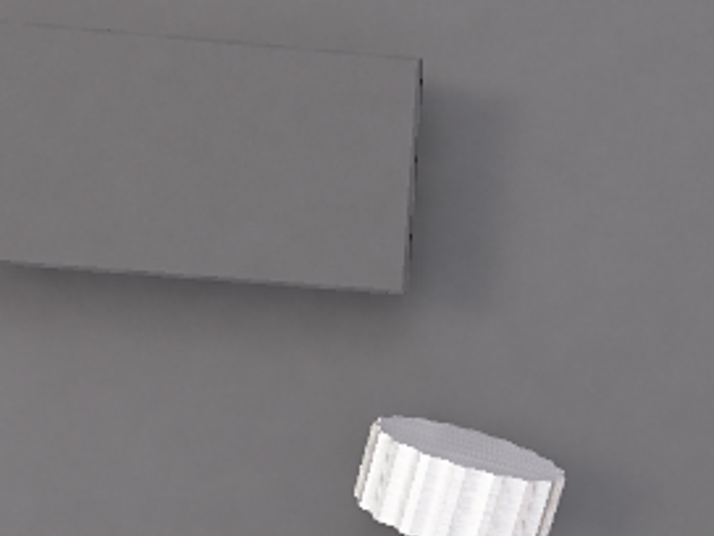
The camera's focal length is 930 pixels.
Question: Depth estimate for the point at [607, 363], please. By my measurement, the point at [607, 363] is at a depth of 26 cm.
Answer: 26 cm

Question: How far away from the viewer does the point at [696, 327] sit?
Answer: 25.8 cm

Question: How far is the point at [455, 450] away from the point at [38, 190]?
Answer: 11.8 cm

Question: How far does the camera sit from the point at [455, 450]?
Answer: 22.9 cm

